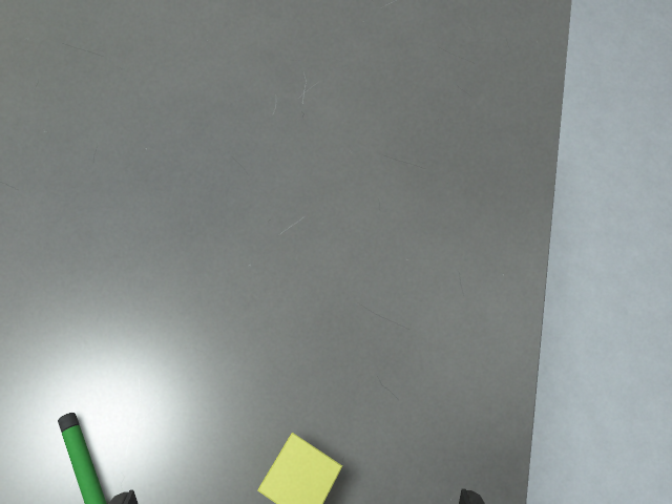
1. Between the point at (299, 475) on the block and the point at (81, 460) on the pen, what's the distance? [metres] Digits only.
0.134
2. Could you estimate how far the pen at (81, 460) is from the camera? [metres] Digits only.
0.259
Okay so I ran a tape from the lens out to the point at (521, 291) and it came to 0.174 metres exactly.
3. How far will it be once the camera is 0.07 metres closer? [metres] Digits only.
0.104
